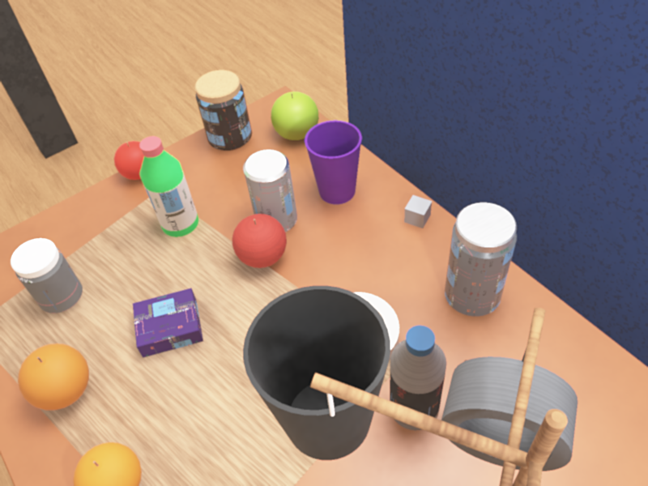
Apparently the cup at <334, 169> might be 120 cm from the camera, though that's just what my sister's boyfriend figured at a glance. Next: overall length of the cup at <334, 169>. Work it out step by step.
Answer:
Distance ≈ 97.0 cm
Opposite edges: (332, 121), (332, 203)
Span in the image = 203 - 121 = 82 px
Focal length ≈ 620 px
Real span = distance · span in the image / focal length = 97.0 · 82 / 620 = 12.8 cm
